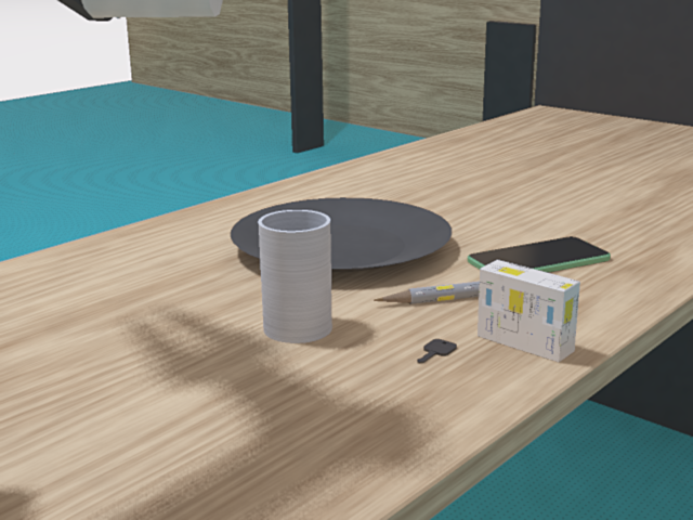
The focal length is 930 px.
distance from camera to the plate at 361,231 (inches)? 45 in.
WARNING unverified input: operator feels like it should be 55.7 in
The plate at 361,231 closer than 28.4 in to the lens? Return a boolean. False
